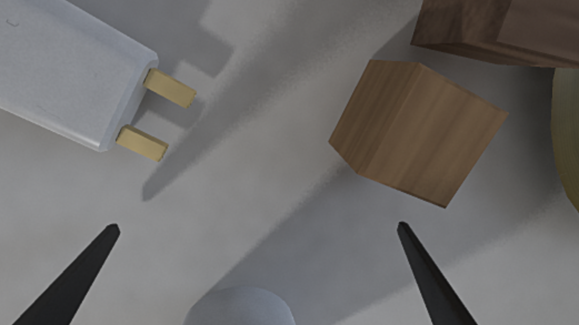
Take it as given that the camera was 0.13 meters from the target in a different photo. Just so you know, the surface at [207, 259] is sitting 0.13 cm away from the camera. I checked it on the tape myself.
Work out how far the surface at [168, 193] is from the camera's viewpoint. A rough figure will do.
0.12 meters
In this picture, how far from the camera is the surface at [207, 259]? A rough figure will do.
0.13 cm can't be right. It looks like about 0.13 meters.
